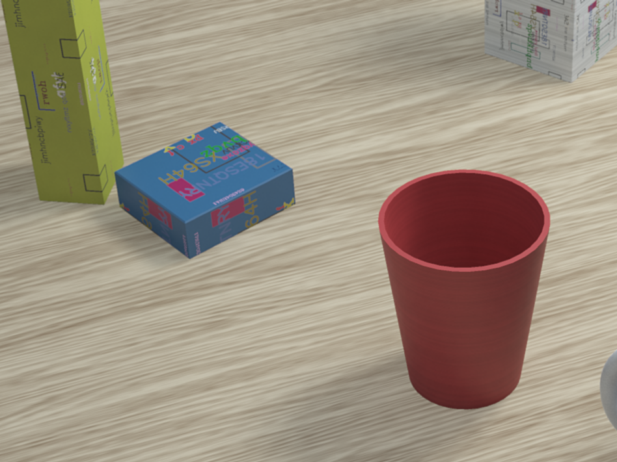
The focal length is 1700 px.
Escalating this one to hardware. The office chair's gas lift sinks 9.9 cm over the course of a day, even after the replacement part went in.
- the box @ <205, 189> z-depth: 100.9 cm
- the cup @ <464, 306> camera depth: 83.7 cm
